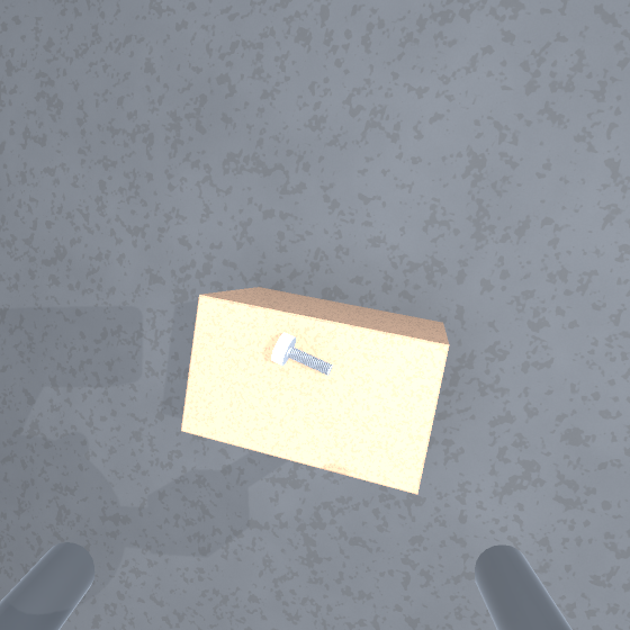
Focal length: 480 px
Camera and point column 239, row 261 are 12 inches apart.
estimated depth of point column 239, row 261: 12 inches
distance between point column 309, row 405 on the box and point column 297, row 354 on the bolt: 1 inch
